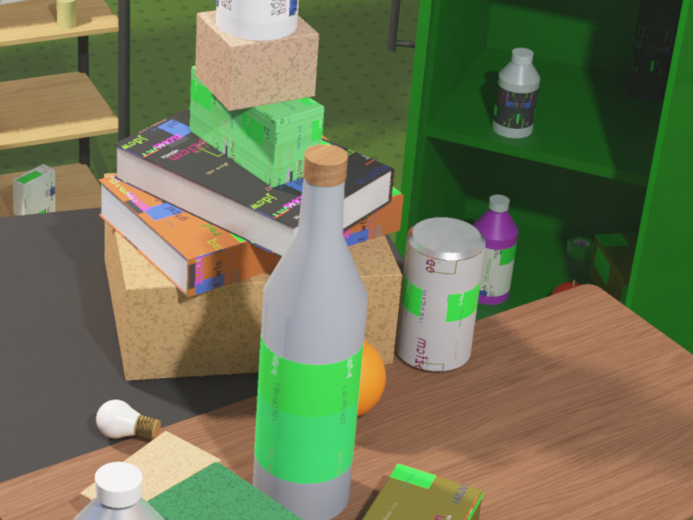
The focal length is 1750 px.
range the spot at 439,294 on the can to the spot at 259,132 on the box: 0.2 m.
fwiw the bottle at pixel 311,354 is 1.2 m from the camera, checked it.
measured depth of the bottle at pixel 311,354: 1.2 m.
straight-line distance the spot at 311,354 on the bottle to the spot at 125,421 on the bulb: 0.21 m.
